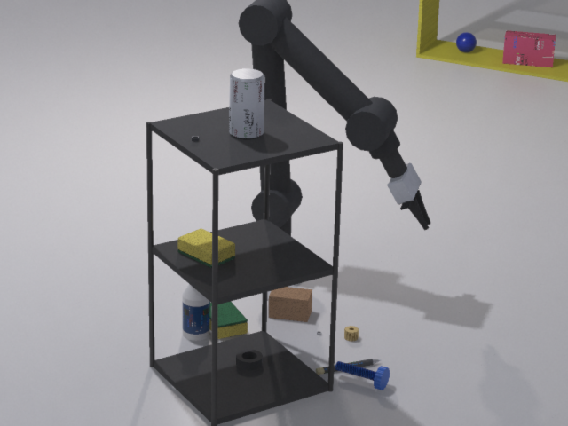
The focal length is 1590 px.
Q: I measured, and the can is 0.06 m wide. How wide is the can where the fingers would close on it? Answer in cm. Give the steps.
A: Real span = 6.0 cm (your figure)
There's nothing to calculate: the width is 6.0 cm.
